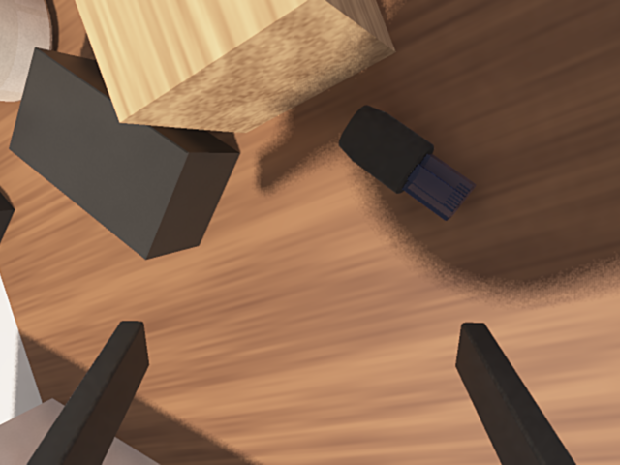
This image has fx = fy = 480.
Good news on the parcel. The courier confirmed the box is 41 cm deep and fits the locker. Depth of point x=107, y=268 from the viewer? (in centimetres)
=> Around 20 cm.
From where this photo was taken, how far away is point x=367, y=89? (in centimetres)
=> Around 14.4 cm.
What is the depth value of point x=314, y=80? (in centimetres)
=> Around 13.6 cm.
